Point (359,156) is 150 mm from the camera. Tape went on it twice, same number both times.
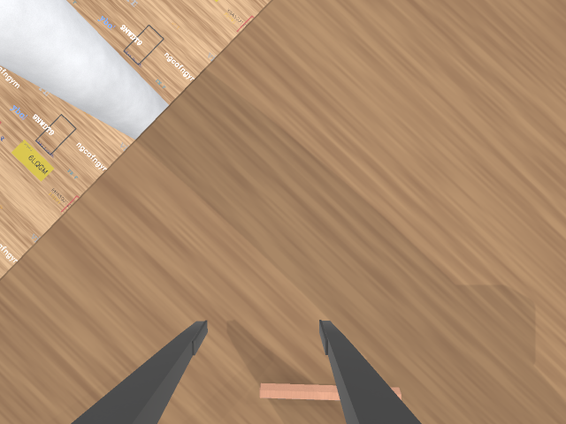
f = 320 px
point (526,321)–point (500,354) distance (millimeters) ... 20
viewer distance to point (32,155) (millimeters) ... 605
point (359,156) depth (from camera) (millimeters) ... 150
